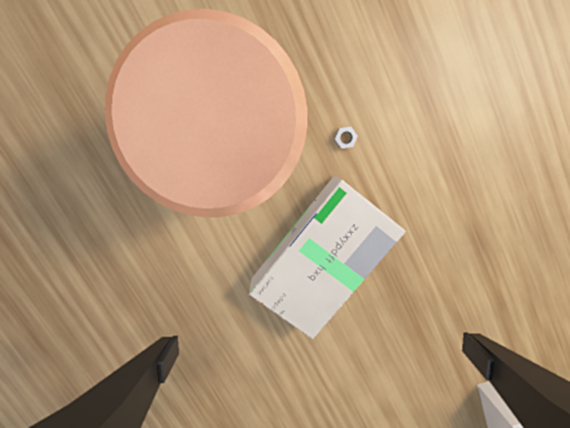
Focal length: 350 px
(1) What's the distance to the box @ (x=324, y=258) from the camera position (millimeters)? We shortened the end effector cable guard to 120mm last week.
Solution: The depth is 220mm.
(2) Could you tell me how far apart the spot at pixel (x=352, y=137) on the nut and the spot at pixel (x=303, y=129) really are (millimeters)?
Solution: It comes to 121mm.
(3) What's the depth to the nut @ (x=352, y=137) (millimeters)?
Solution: Around 228mm.
